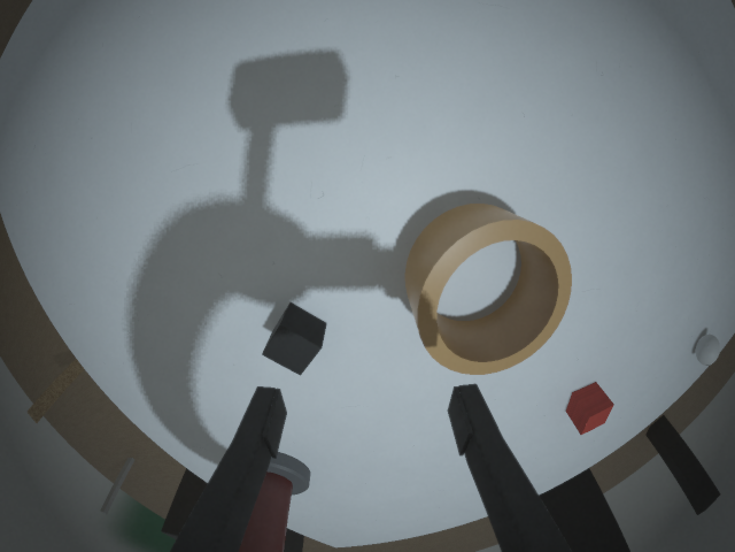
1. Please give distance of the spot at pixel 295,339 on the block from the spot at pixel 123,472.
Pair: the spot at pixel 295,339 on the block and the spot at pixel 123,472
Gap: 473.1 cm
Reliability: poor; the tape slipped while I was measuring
267.9 cm
